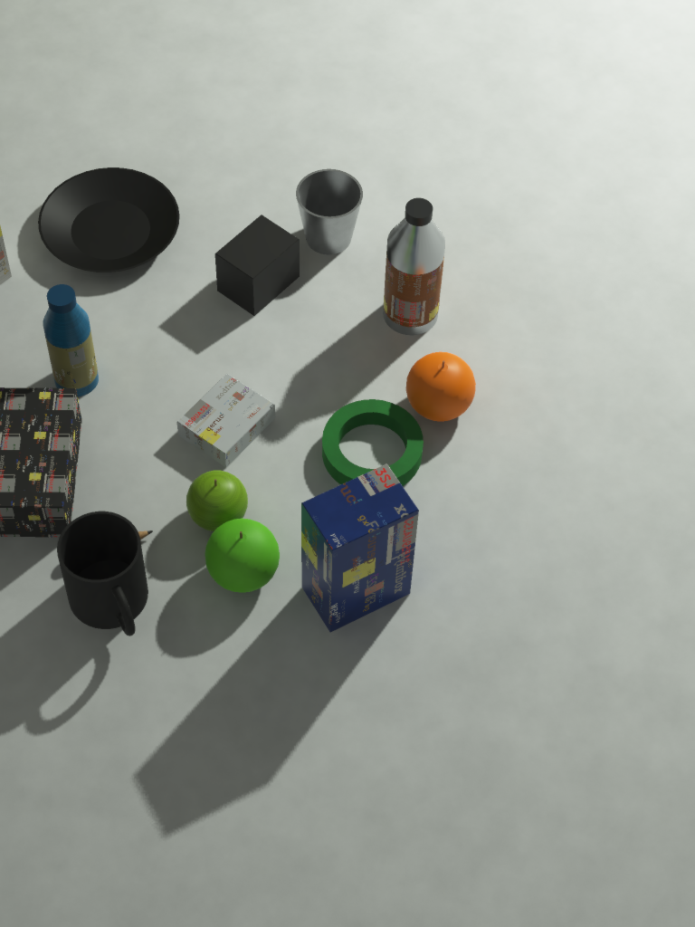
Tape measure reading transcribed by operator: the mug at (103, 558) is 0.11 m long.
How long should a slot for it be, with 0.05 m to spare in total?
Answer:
0.16 m
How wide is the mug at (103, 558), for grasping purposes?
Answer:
0.07 m
